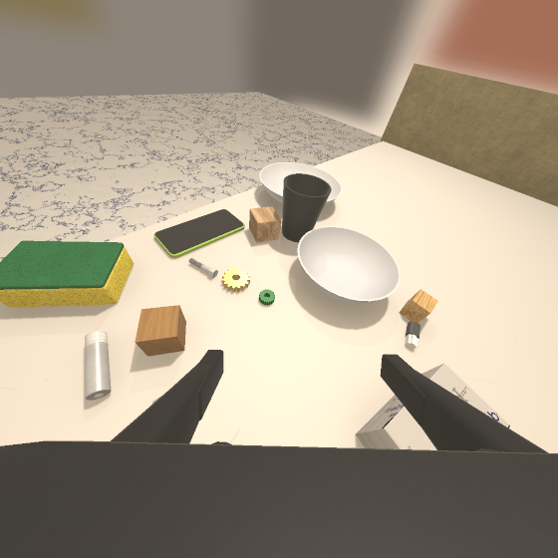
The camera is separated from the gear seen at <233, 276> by 12.2 in.
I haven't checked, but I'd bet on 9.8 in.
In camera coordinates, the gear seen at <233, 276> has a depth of 12.2 in.
